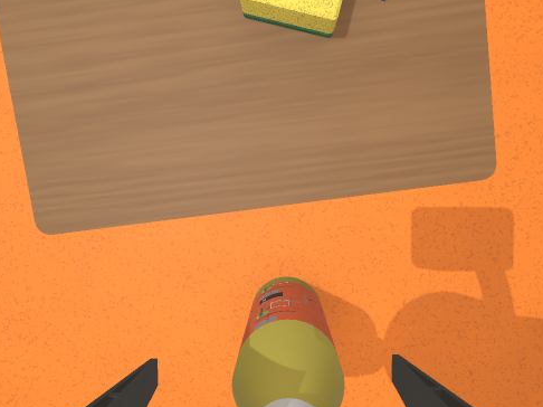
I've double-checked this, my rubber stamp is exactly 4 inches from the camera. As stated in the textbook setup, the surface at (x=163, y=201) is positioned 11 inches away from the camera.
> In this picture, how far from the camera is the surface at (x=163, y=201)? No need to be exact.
11 inches.
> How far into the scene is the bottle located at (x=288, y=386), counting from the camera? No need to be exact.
6 inches.
